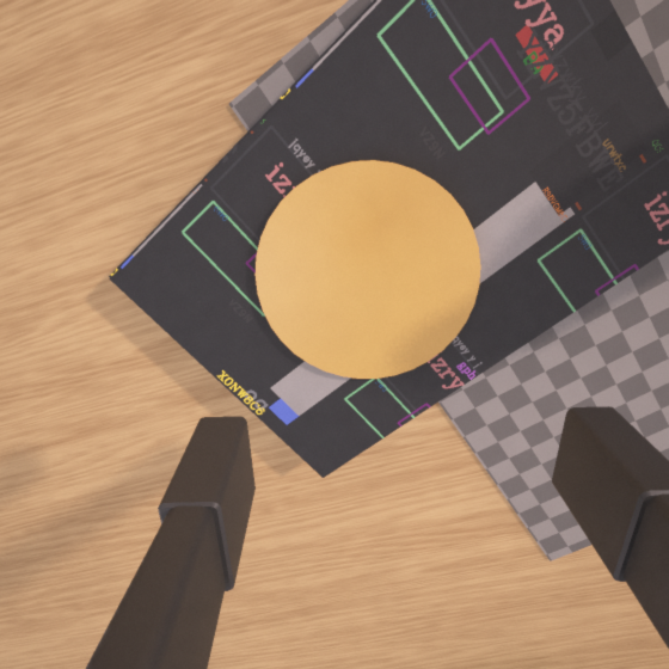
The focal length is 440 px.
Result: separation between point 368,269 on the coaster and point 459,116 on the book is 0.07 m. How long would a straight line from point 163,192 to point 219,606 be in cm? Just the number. 19
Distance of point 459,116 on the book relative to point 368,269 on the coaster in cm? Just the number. 7
